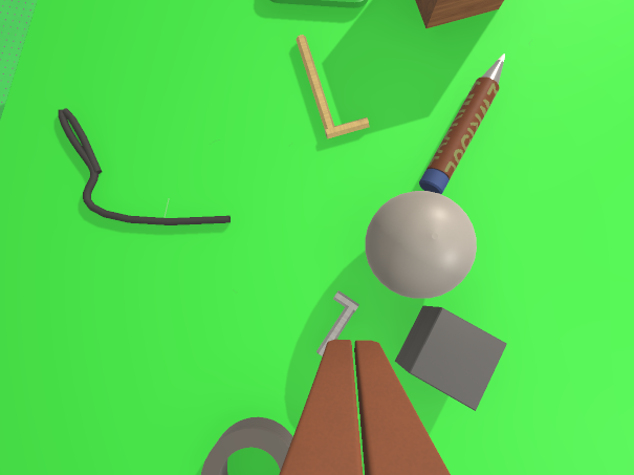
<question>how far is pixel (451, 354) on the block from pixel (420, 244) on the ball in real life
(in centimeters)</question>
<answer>5.8 centimetres</answer>
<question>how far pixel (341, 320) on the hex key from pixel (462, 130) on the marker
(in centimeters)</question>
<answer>13.3 centimetres</answer>
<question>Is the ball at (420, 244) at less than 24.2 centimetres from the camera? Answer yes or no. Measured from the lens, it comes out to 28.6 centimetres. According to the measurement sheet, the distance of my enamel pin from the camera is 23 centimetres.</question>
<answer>no</answer>
